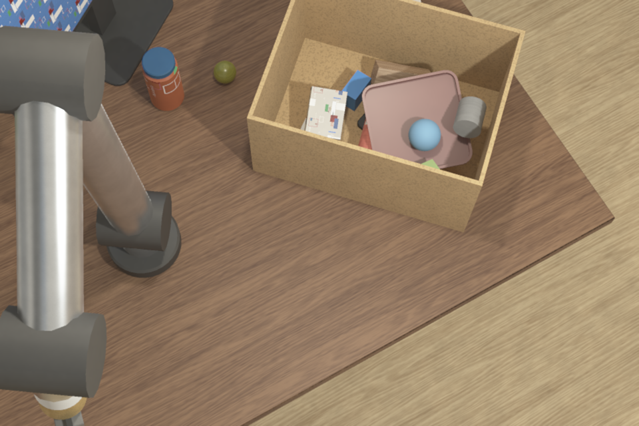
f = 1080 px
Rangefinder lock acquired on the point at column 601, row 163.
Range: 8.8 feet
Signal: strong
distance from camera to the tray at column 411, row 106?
5.6 feet.
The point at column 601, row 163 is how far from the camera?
8.8 feet.
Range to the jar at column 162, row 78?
5.6 feet.
